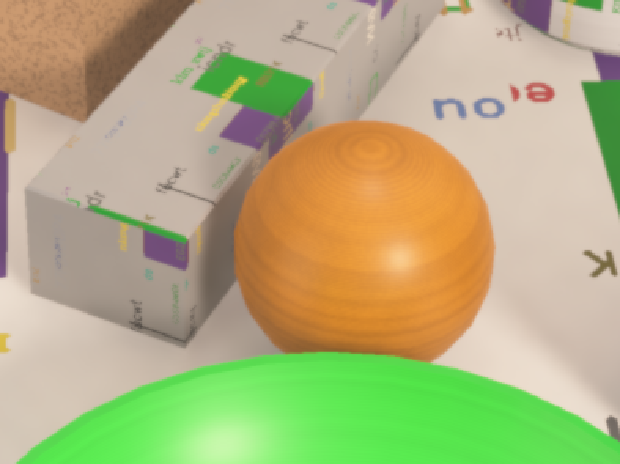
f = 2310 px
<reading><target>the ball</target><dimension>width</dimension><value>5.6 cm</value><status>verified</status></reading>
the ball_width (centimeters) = 5.6
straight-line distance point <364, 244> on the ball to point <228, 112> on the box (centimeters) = 7.2
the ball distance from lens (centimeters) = 48
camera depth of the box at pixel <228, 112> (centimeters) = 53.7
